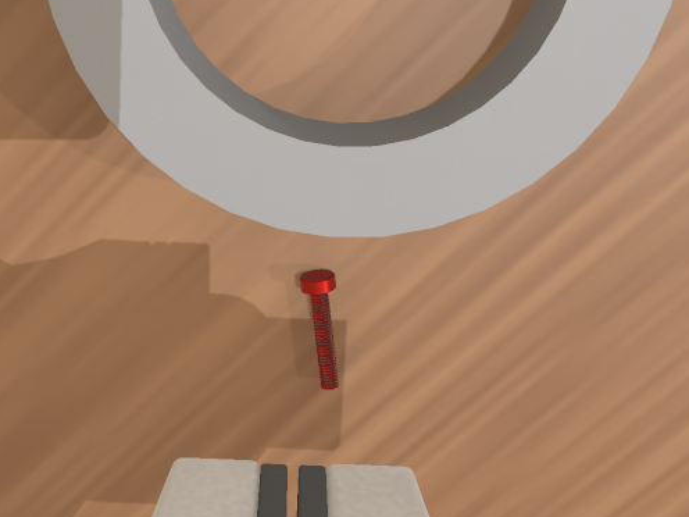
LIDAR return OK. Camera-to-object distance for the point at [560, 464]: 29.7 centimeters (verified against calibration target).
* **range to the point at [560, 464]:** 29.7 centimeters
